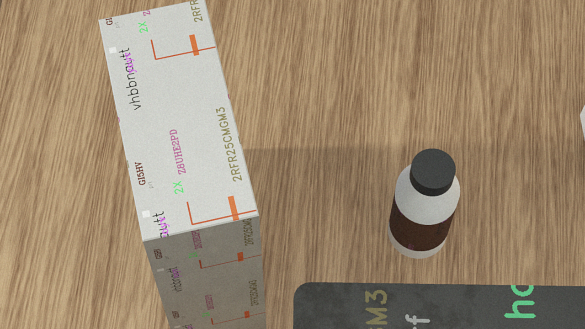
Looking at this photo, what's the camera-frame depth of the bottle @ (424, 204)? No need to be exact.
about 78 cm
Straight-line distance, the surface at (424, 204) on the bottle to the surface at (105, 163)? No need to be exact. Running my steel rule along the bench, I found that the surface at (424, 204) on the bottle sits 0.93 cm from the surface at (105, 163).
It looks closer to 26 cm, so I'd double-check that 0.93 cm.
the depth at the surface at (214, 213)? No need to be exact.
about 65 cm
